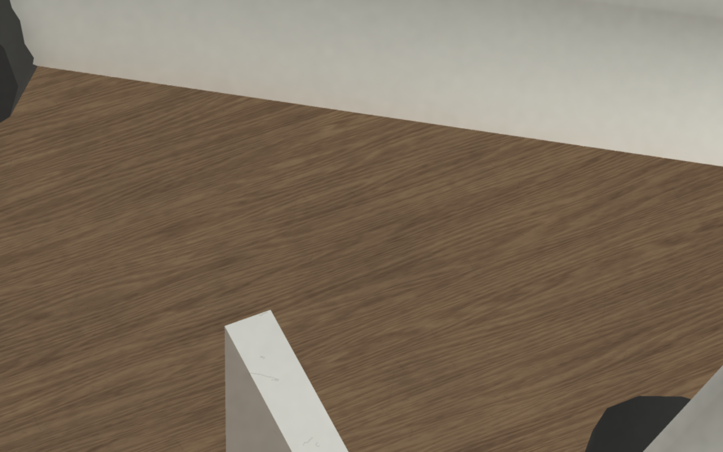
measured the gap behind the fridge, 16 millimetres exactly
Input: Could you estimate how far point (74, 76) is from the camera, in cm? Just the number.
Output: 248.4
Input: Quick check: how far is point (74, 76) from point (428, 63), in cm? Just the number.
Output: 148.1
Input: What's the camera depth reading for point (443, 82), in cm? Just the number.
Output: 102.9
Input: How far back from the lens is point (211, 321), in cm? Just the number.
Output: 233.4
